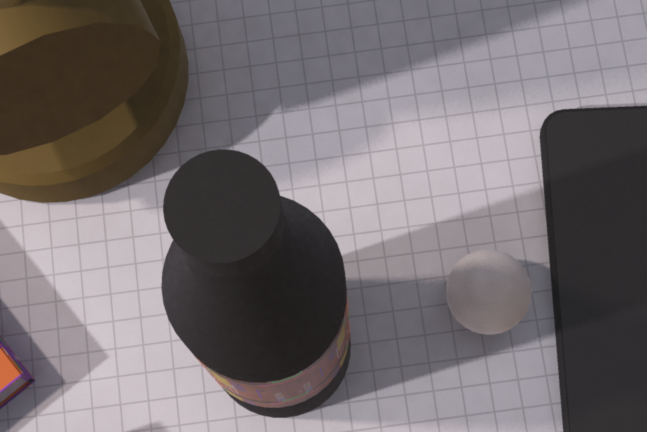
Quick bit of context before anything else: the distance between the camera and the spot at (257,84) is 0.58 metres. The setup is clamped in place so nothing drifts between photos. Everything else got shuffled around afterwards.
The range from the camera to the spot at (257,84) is 0.58 metres.
